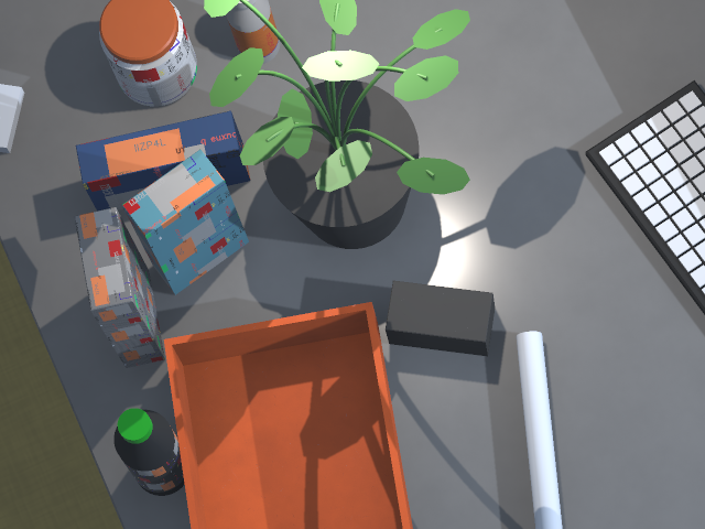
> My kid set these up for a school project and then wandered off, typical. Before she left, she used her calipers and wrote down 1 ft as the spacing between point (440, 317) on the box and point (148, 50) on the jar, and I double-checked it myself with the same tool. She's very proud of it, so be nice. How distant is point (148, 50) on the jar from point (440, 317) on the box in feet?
1 ft
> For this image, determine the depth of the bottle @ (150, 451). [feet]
Depth: 6.7 ft.
